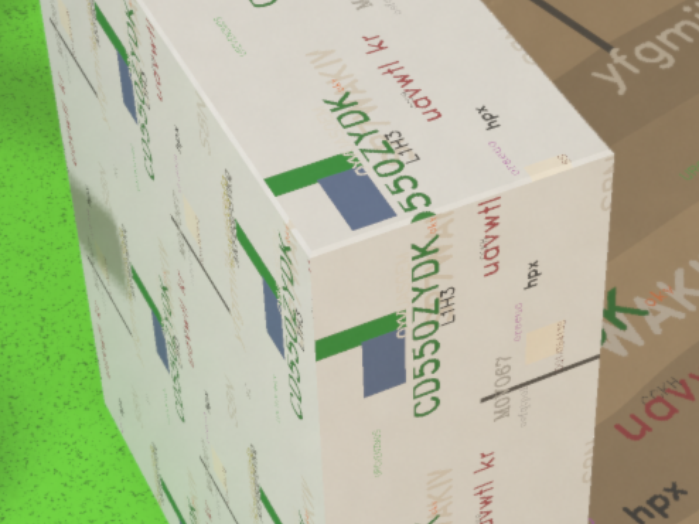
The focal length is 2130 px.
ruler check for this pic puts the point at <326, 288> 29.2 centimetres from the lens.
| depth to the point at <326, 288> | 29.2 centimetres |
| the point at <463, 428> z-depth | 32.5 centimetres |
